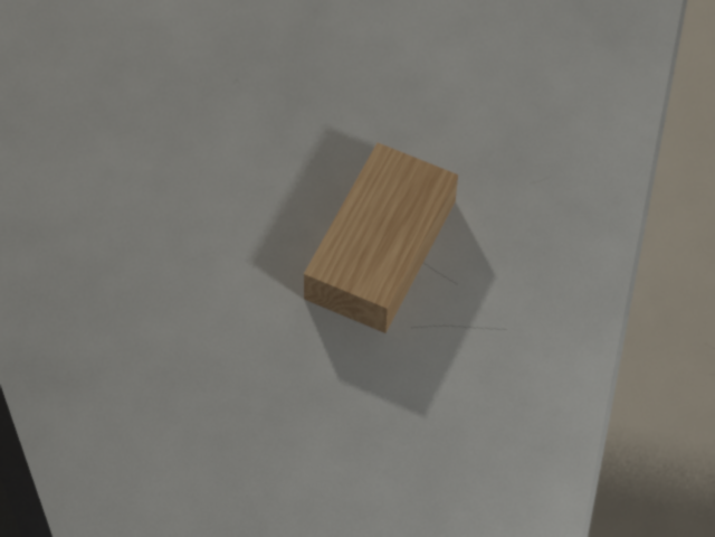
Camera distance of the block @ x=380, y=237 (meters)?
0.824 m
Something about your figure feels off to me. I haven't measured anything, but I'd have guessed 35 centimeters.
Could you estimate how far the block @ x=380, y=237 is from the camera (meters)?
0.824 m
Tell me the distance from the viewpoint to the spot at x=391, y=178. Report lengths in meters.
0.837 m
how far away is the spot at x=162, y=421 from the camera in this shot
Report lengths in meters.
0.804 m
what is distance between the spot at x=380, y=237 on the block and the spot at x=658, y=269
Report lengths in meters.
1.024 m
